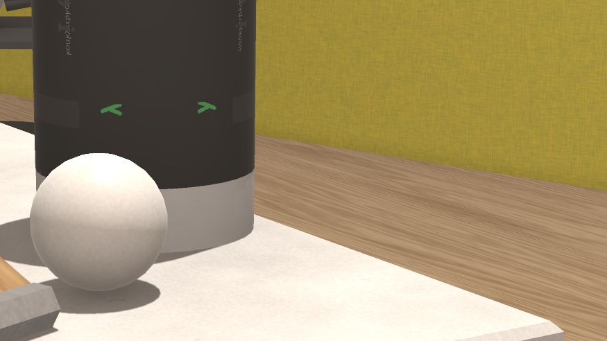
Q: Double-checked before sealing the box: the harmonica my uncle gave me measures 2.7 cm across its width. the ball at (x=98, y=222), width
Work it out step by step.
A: Depth ≈ 33.9 cm
Endpoints: (30, 222), (167, 222)
Size in the image = 167 − 30 = 137 px
Focal length ≈ 1650 px
Physical size = depth × size in the image ÷ focal length = 33.9 × 137 ÷ 1650 = 2.8 cm
